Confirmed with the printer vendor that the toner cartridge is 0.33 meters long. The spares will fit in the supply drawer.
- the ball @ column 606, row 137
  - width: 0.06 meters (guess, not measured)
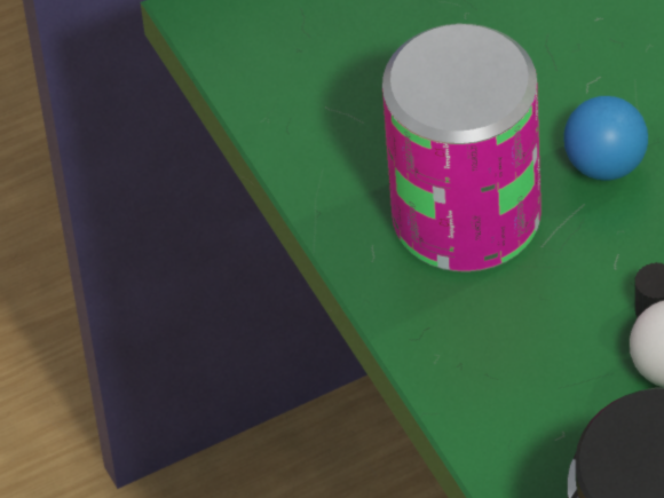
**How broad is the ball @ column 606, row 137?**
0.04 meters

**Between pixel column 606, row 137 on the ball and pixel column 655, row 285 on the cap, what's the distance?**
0.09 meters

